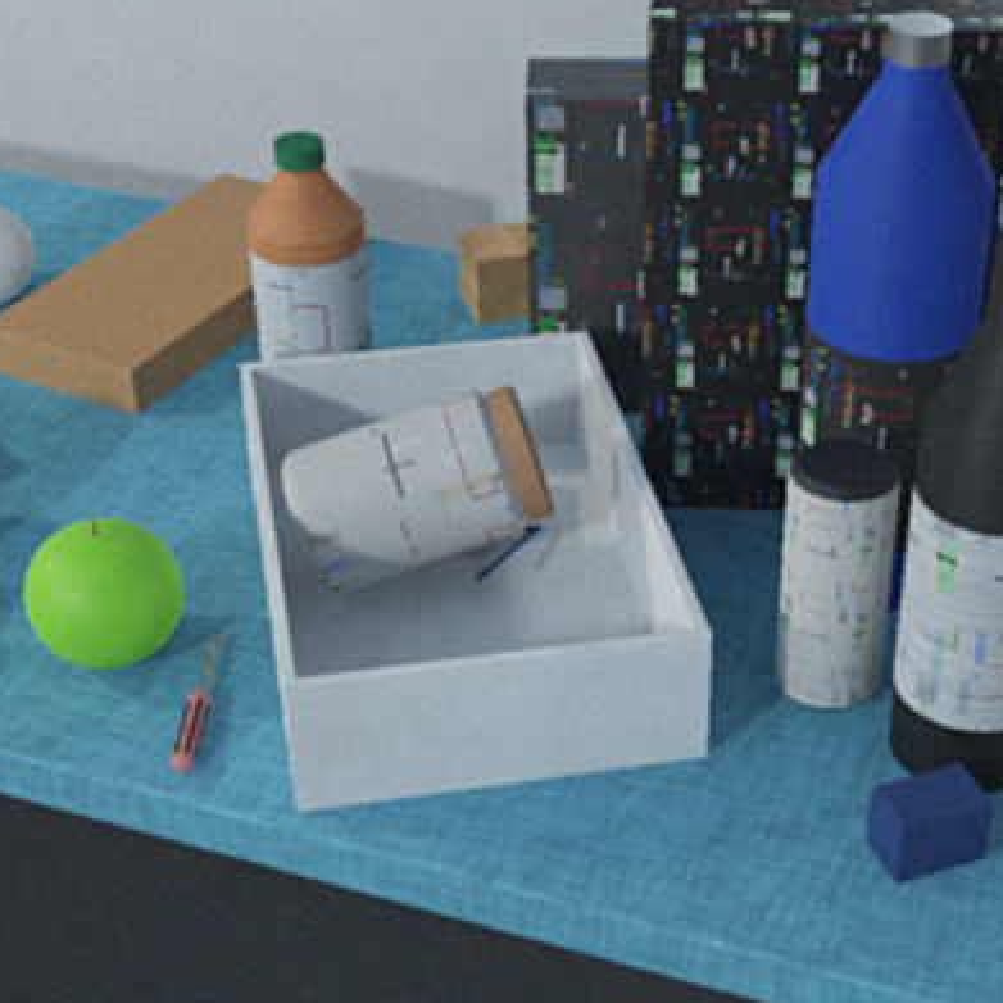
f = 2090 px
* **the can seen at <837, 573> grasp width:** 2.1 inches
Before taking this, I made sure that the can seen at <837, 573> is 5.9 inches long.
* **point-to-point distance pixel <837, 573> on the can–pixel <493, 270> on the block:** 19.1 inches
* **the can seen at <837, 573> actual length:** 5.9 inches
